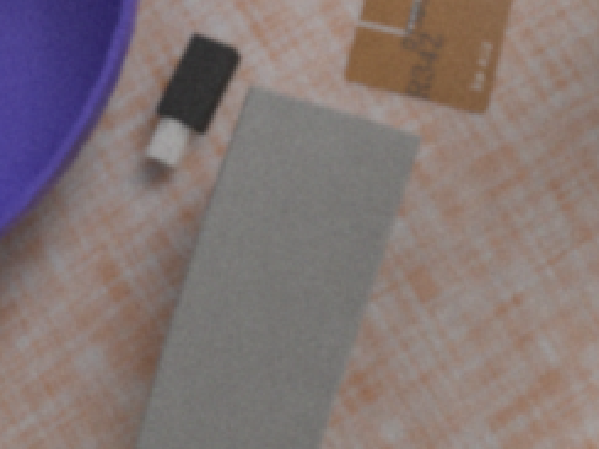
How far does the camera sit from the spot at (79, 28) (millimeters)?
254 mm
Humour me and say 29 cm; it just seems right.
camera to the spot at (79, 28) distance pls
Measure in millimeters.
254 mm
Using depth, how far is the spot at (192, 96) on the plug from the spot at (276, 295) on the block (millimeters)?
91 mm
